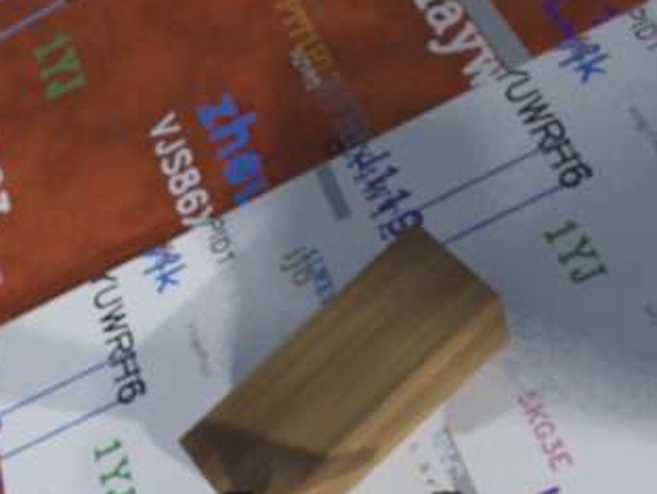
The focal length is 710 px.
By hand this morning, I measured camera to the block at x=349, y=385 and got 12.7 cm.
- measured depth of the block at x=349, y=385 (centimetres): 12.7
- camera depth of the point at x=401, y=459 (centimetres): 14.1
